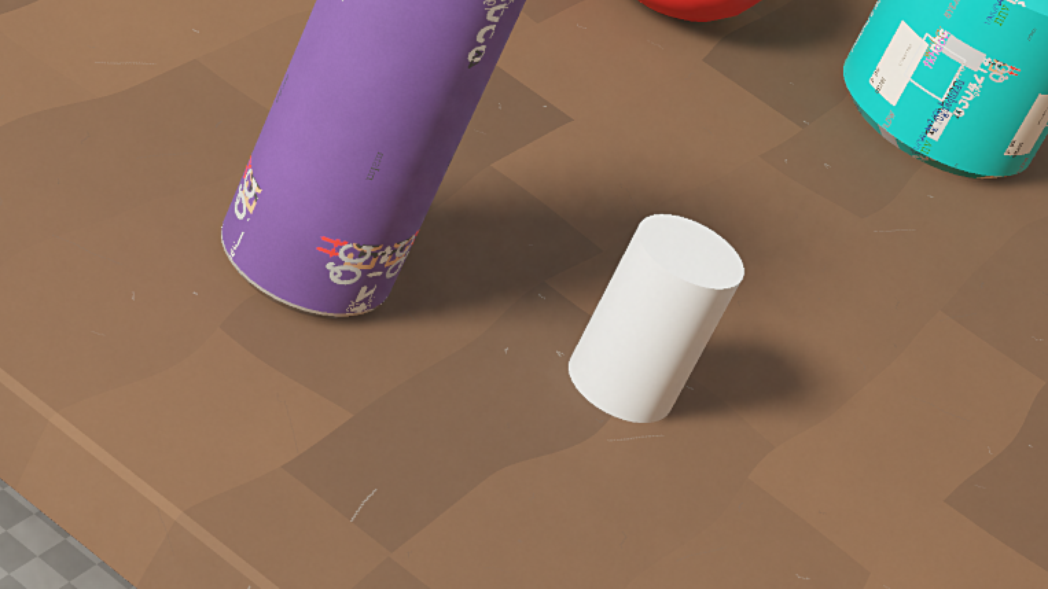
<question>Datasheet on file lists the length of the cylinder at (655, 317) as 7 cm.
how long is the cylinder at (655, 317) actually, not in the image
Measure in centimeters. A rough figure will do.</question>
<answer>7 cm</answer>
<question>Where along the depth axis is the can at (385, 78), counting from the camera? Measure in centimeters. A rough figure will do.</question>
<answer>82 cm</answer>
